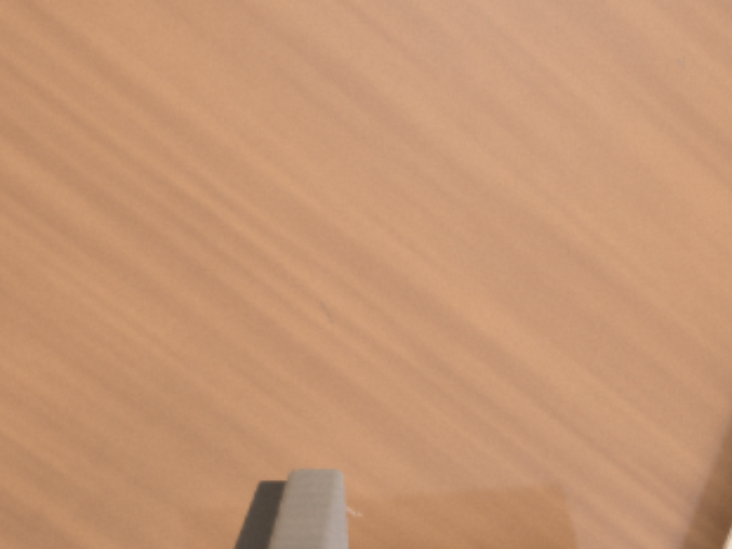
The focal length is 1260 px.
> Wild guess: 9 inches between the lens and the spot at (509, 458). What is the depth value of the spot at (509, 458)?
around 10 inches
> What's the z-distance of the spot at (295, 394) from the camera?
around 9.8 inches
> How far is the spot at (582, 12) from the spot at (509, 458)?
around 3.5 inches
